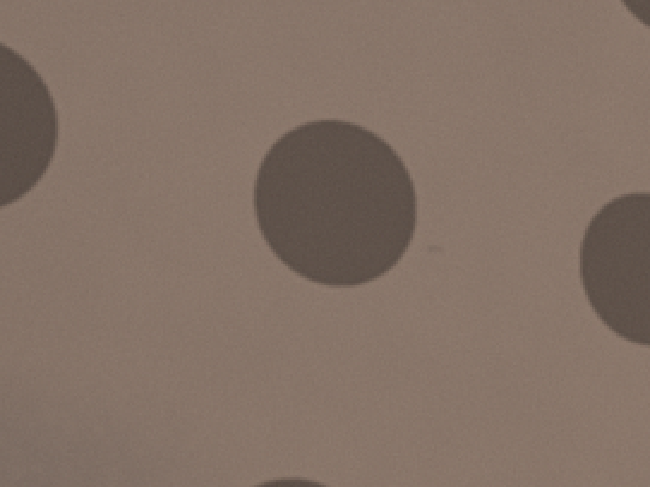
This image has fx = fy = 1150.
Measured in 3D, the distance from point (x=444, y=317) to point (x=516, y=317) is 0.5 inches.
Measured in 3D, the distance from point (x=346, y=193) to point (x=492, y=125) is 1.1 inches.
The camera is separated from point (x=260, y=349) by 6.8 inches.
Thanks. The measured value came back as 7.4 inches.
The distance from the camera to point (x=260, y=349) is 7.4 inches.
